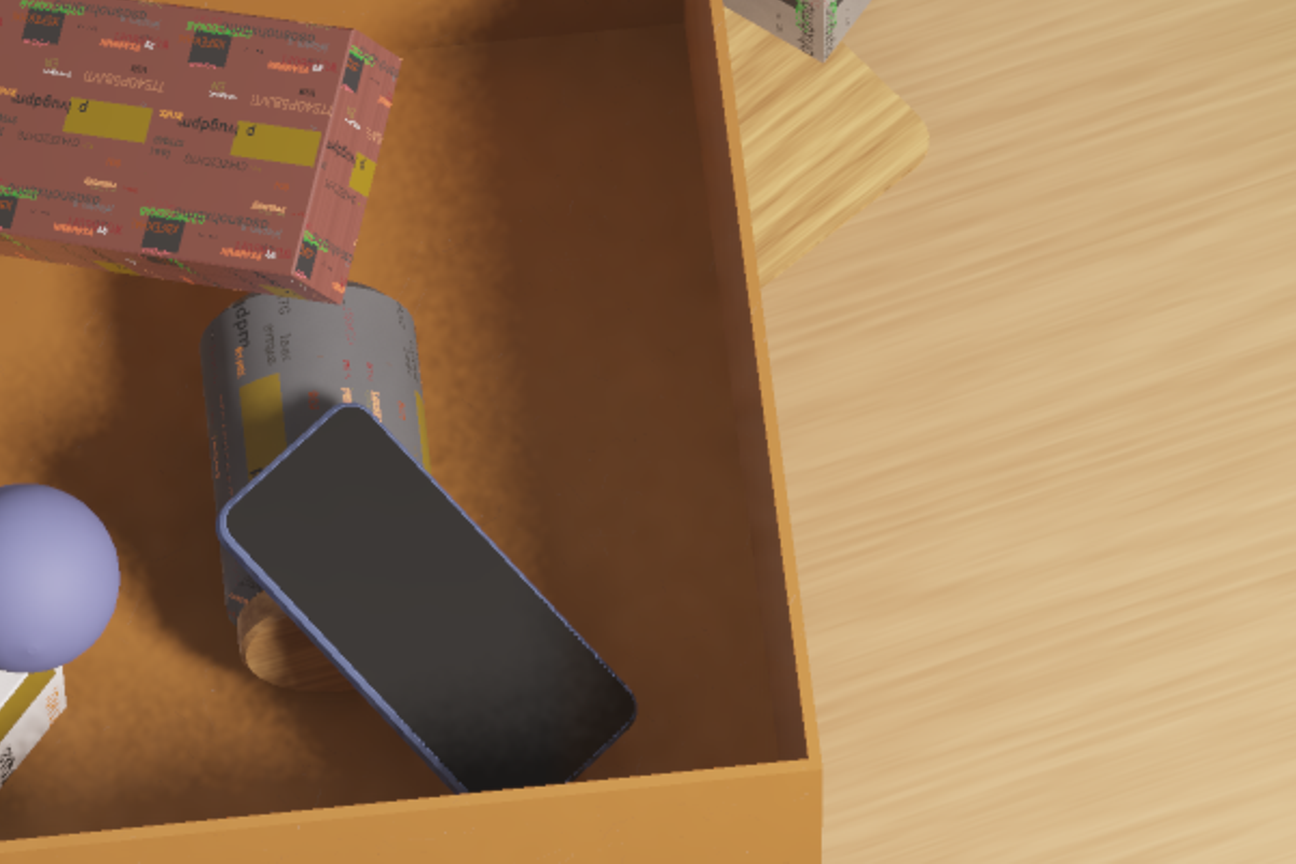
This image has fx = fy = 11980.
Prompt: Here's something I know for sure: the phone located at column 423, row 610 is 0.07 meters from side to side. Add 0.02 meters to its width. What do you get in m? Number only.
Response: 0.09

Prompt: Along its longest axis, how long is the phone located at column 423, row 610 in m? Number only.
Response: 0.15

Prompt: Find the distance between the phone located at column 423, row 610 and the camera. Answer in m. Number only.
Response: 4.05

